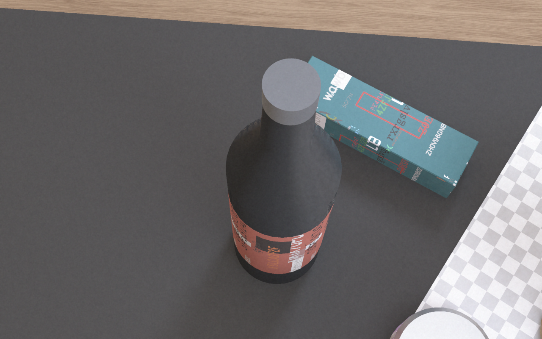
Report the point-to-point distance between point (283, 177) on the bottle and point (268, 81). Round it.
around 8 cm
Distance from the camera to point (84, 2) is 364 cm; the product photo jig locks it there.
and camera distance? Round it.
364 cm
